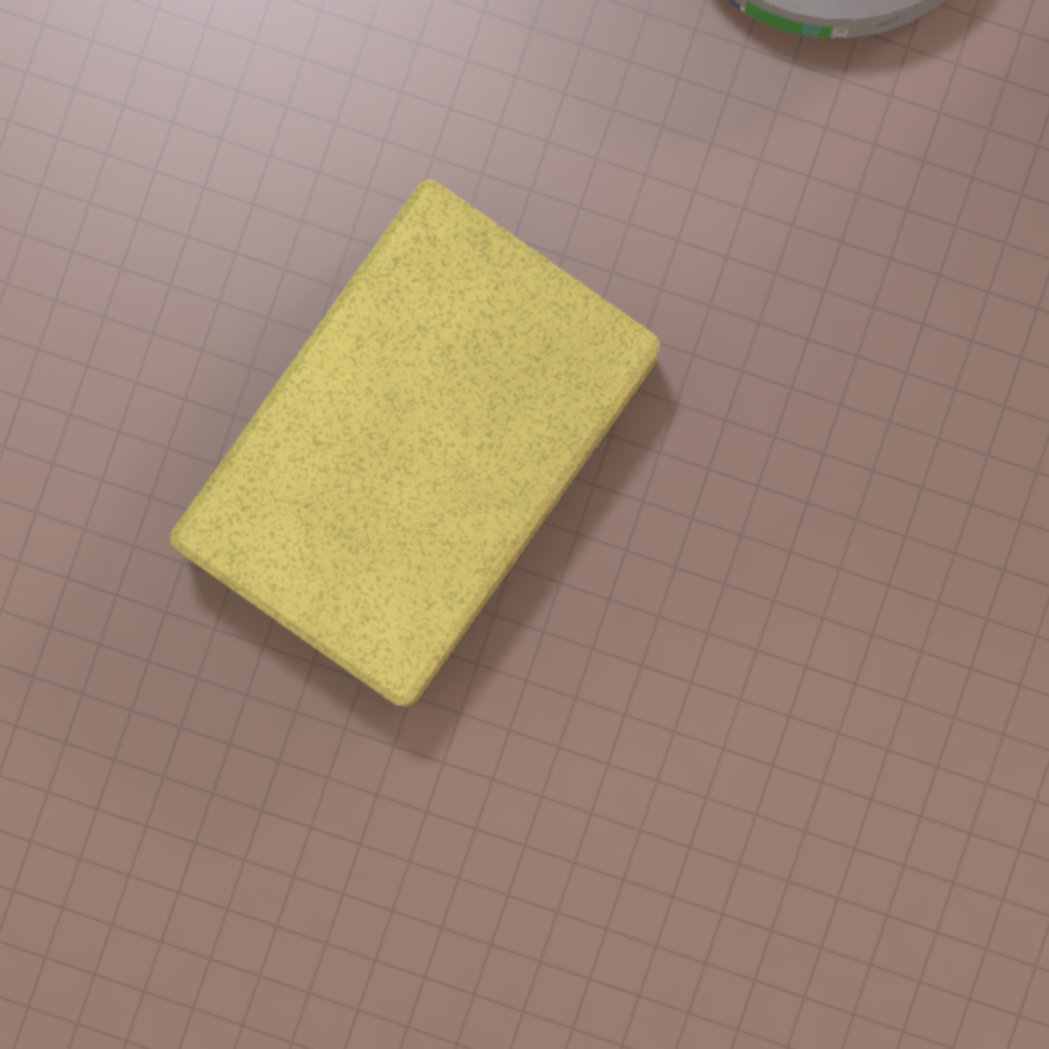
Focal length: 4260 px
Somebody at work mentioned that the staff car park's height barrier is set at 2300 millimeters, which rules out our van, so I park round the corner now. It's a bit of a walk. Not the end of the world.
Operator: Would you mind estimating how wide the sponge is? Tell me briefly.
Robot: It measures about 69 millimeters.
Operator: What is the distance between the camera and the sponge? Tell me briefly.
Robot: About 995 millimeters from the camera.
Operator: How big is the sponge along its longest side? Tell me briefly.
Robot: About 105 millimeters.
